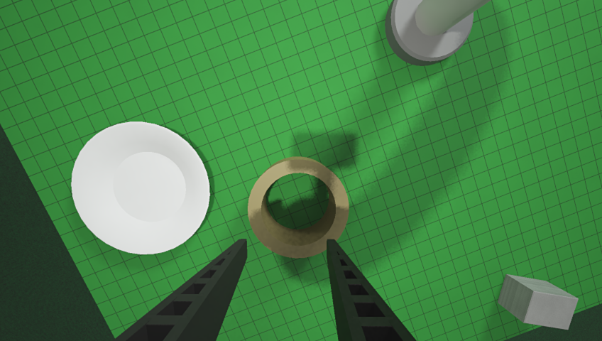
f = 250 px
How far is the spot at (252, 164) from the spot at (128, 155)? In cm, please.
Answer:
13.9
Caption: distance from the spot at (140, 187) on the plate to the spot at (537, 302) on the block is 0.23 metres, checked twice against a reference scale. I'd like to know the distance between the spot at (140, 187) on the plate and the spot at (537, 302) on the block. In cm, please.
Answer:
23
